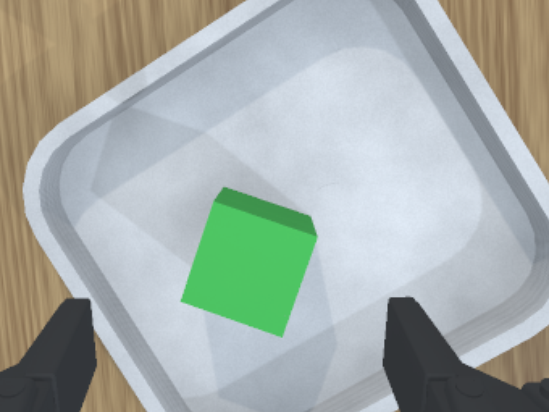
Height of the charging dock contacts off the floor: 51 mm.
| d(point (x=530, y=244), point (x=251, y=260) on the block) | 114 mm. |
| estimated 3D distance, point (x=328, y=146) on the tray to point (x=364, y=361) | 89 mm. |
